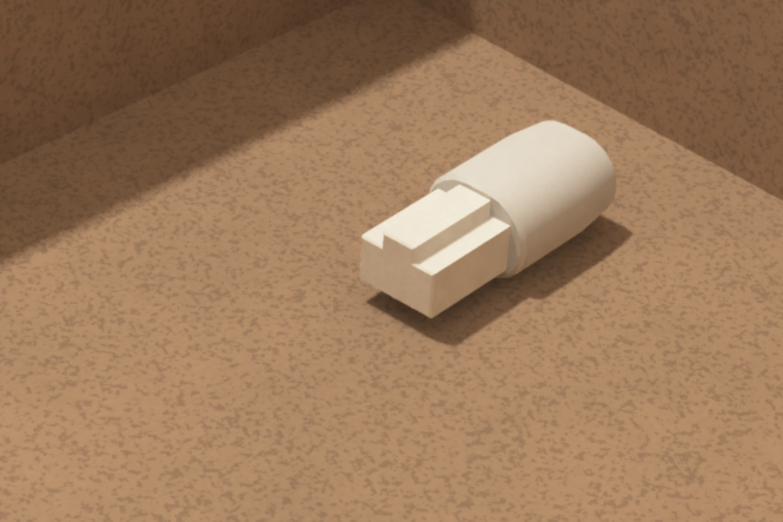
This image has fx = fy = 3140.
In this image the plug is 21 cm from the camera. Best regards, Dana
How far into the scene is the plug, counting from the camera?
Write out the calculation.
Depth = 21.0 cm (your figure)
There's nothing to calculate: the depth is 21.0 cm.
